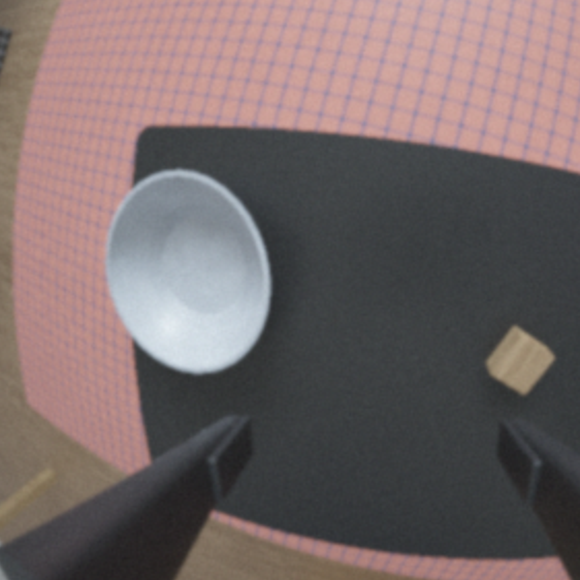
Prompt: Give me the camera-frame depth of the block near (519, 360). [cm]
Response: The camera depth at the block near (519, 360) is 19.7 centimeters.

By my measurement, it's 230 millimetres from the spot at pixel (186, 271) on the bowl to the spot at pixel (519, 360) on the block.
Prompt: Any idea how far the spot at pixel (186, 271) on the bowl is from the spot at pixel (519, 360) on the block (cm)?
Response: Going straight from the spot at pixel (186, 271) on the bowl to the spot at pixel (519, 360) on the block covers 23 centimeters.

